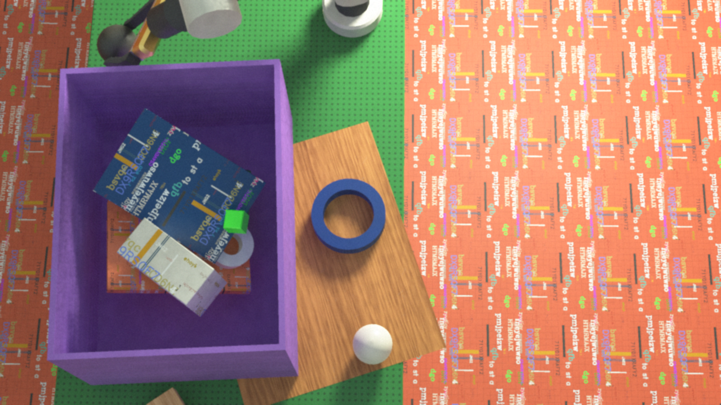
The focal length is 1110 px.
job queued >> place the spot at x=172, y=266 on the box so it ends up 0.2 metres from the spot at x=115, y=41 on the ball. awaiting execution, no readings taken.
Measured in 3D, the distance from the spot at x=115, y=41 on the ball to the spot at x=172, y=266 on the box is 0.38 metres.
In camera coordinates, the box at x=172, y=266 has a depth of 1.45 metres.
